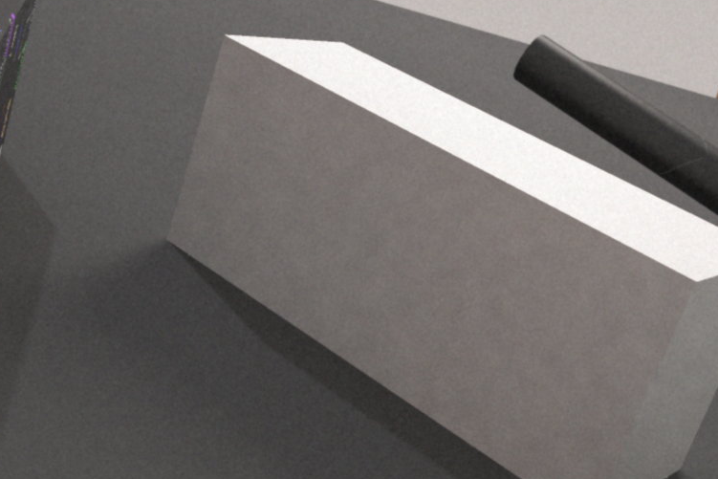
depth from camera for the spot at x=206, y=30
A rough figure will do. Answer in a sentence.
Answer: The spot at x=206, y=30 sits 67 centimeters from the camera.
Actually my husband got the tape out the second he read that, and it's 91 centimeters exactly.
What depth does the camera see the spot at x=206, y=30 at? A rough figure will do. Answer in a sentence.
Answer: The depth at the spot at x=206, y=30 is 91 centimeters.
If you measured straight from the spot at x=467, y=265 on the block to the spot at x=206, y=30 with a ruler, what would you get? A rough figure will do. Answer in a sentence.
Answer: The spot at x=467, y=265 on the block and the spot at x=206, y=30 are 54 centimeters apart.
